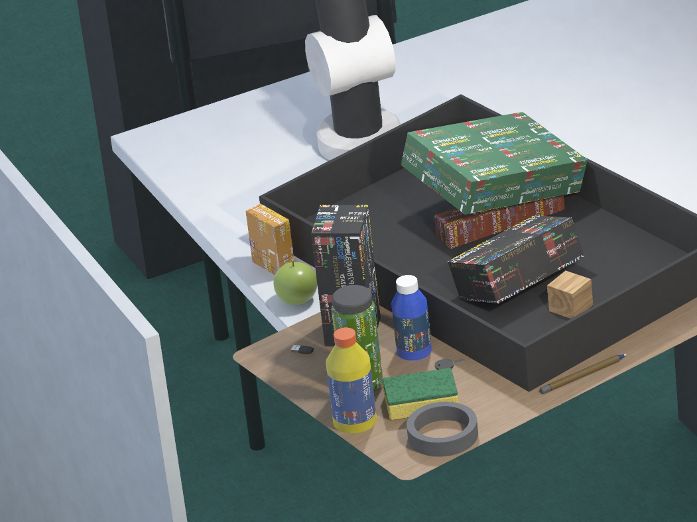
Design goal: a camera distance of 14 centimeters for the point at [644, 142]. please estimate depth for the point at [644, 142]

581 centimeters

